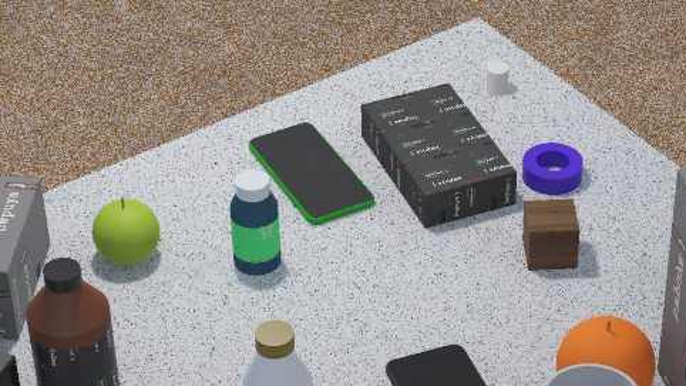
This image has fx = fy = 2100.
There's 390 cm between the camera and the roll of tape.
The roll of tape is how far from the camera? 390 cm
